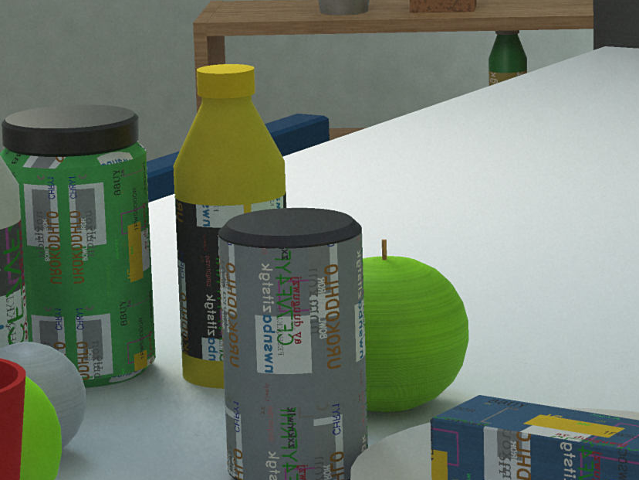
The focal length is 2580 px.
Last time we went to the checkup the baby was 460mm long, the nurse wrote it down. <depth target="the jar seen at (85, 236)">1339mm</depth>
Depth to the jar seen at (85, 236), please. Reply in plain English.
1339mm from the camera.
